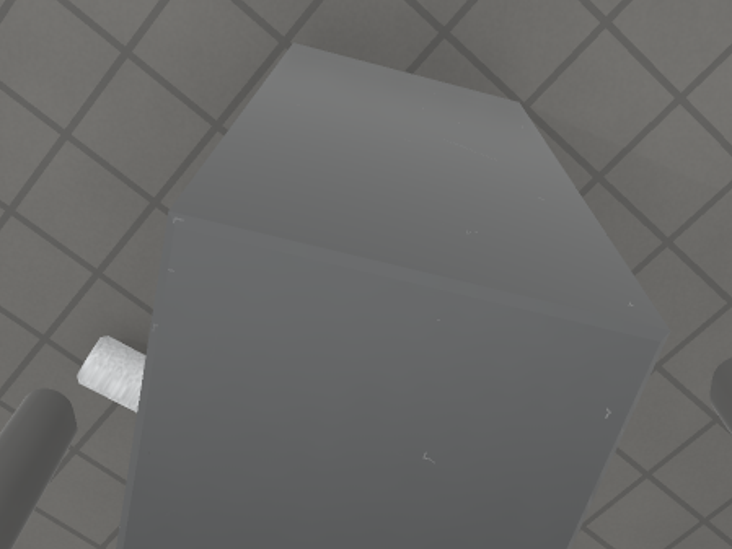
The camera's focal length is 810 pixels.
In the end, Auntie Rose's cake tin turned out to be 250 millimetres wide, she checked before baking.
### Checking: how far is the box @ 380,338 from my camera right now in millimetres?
Roughly 66 millimetres

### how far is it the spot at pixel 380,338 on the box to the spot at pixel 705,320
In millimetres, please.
Roughly 118 millimetres

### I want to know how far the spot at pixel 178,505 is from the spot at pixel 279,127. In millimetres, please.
Roughly 42 millimetres

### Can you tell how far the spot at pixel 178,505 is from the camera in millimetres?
Roughly 73 millimetres

